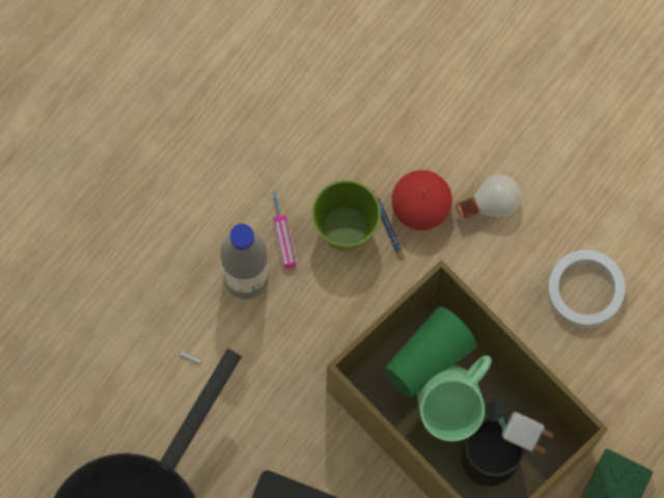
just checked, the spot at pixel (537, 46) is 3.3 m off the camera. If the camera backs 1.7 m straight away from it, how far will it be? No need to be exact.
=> Going by the figure you gave, it's 5 m.
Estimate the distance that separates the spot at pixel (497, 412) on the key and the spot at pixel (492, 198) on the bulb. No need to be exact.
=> Straight line: 0.3 m.
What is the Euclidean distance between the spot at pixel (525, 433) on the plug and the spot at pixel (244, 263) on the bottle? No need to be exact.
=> Straight line: 0.4 m.
